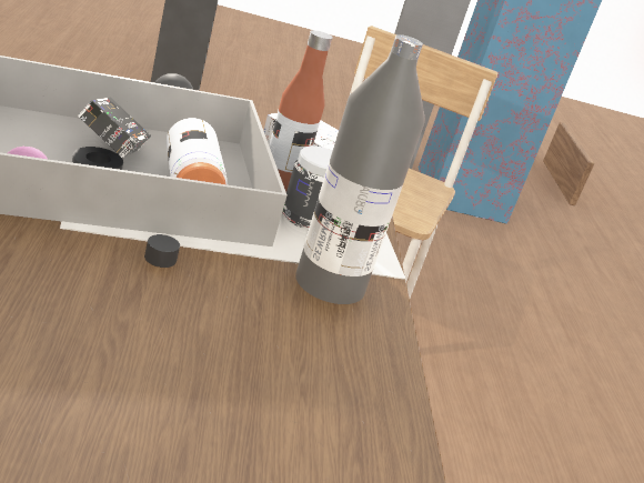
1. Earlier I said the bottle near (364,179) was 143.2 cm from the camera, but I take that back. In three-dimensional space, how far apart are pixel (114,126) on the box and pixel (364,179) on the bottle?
37.4 cm
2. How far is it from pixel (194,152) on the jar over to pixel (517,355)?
197.9 cm
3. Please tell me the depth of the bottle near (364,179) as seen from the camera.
92.2 cm
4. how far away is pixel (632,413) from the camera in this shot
270.4 cm
